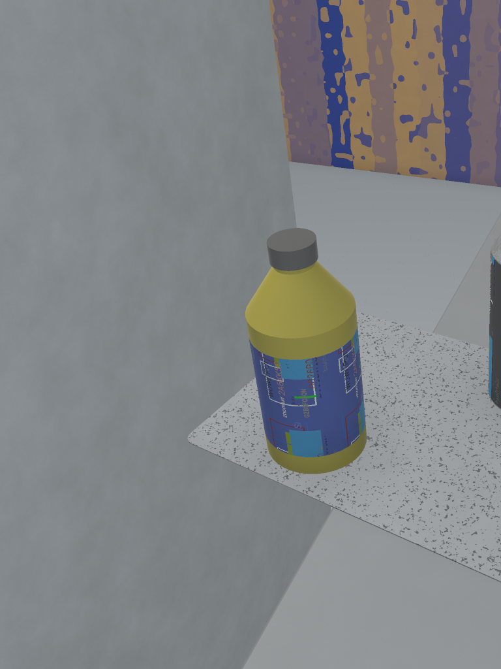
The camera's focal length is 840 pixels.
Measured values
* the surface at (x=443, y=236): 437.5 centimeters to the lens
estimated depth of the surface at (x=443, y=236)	437.5 centimeters
